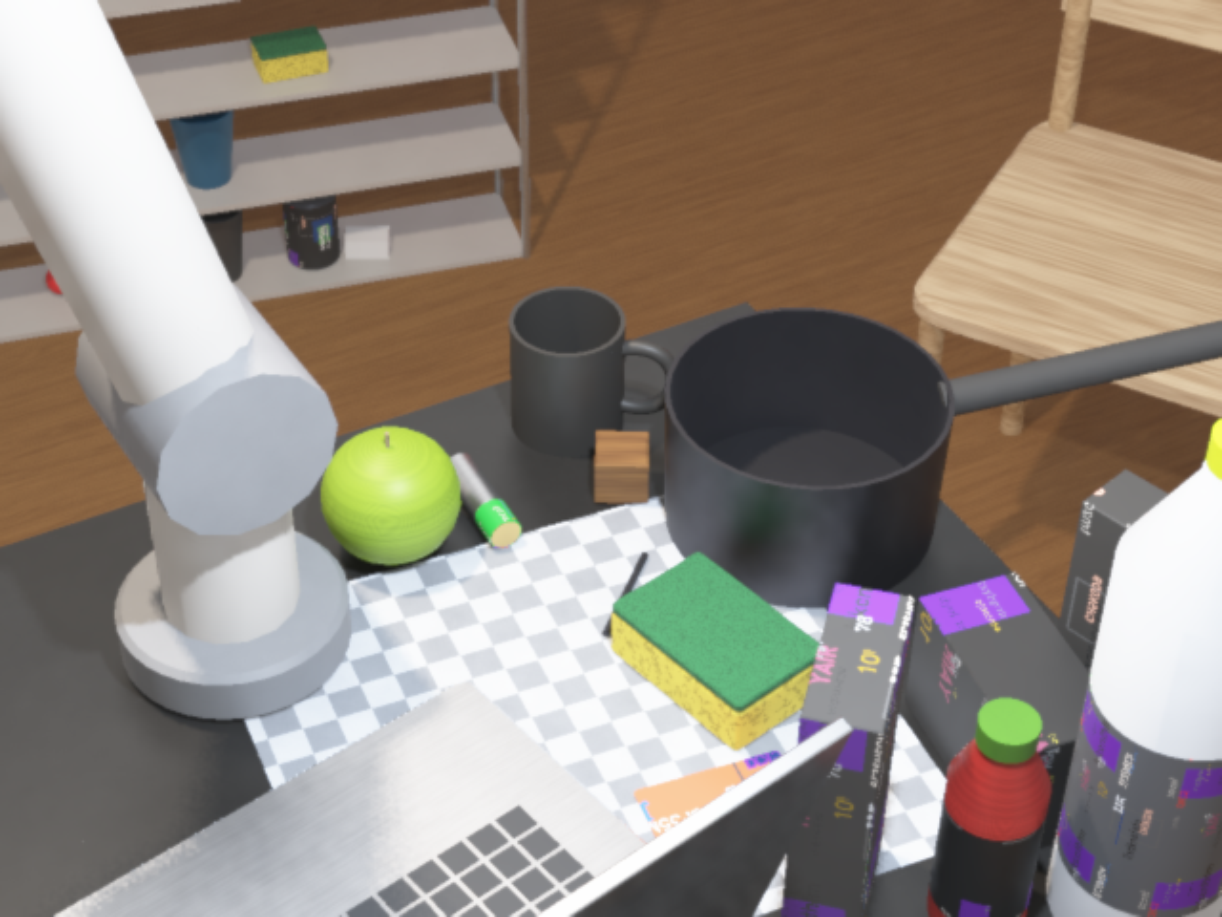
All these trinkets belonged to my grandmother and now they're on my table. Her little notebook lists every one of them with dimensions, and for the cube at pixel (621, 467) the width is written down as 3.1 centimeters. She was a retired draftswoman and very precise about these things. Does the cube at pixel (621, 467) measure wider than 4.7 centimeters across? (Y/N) N.
